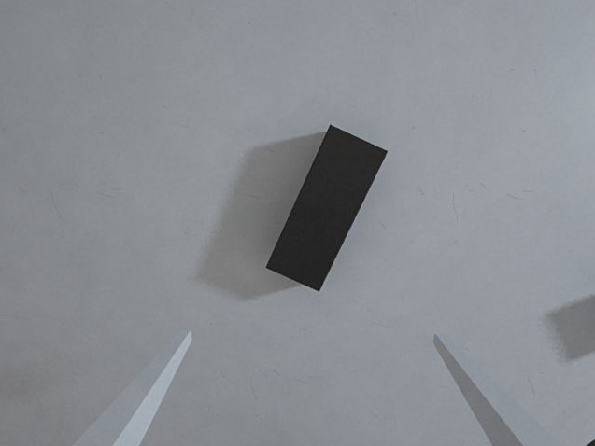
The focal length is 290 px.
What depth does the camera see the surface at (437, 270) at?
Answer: Approximately 22.3 centimeters.
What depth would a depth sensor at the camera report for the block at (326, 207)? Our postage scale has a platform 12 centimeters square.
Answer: Approximately 19.4 centimeters.
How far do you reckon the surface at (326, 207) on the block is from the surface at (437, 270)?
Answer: Approximately 10.2 centimeters.
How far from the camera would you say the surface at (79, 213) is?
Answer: Approximately 23 centimeters.
